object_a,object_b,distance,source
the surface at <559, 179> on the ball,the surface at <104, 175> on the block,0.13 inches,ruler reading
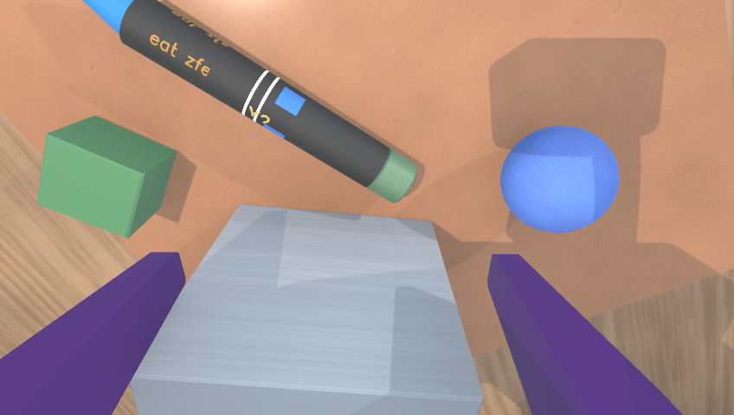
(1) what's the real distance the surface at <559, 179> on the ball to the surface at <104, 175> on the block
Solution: It looks closer to 6.2 inches, so I'd double-check that 0.13 inches.
